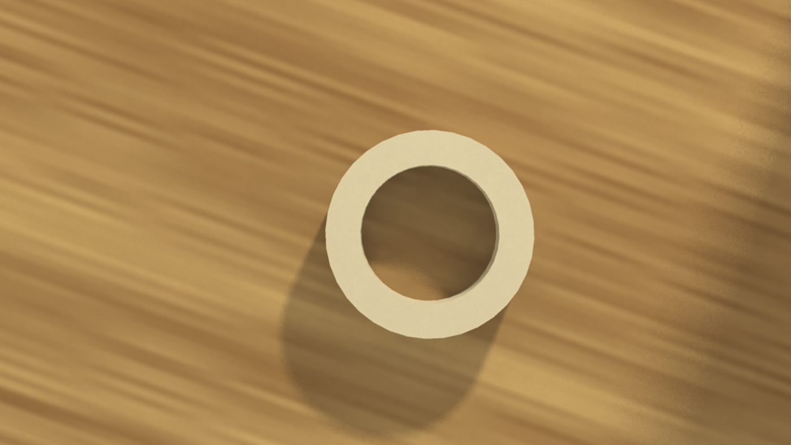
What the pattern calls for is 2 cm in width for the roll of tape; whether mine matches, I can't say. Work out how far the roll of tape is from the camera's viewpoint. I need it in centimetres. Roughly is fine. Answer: 59 cm
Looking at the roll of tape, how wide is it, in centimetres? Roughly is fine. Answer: 5 cm
